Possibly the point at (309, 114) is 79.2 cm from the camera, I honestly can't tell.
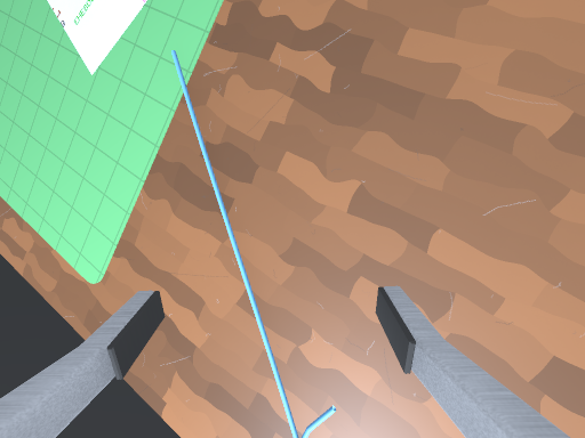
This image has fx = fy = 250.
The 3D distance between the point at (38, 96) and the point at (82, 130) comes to 7.8 cm.
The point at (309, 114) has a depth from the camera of 16.6 cm.
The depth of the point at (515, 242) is 13.1 cm.
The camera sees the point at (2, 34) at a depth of 27.5 cm.
